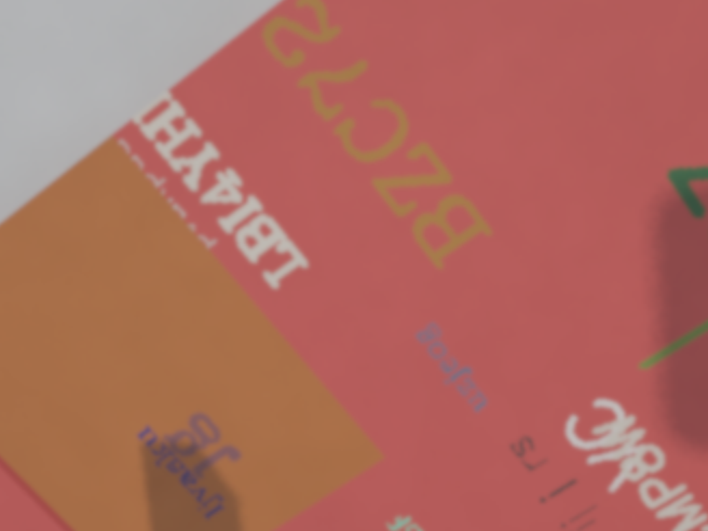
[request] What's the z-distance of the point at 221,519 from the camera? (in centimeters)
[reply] 17
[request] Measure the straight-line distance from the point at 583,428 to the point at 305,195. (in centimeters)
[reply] 5
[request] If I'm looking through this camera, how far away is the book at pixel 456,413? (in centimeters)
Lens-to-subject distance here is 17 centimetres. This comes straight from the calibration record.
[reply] 17
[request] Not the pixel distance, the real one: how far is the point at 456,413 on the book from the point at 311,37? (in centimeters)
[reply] 6
